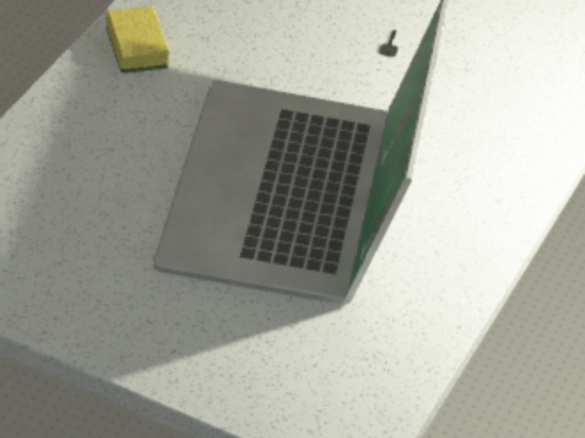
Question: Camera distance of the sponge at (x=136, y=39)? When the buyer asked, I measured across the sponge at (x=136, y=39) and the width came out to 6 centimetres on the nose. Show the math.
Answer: Physical size = 6.0 cm, as given
Opposite edges: (114, 47), (161, 31)
Size in pixels = sqrt((161 - 114)**2 + (47 - 31)**2) = 50 px
Focal length ~ 2380 px
Distance = focal length * physical size / size in pixels = 2380 * 6.0 / 50 = 285.6 cm
